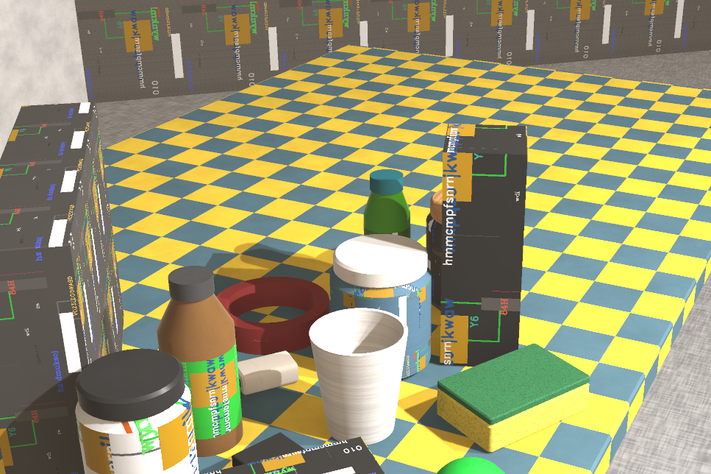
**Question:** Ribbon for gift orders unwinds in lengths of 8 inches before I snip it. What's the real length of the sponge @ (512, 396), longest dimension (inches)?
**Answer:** about 4.2 inches

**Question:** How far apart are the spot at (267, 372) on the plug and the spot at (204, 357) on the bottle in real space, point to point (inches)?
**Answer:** about 4.3 inches

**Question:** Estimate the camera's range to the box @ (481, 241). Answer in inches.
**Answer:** about 31.8 inches

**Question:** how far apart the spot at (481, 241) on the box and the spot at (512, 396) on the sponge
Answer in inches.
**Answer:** about 4.9 inches

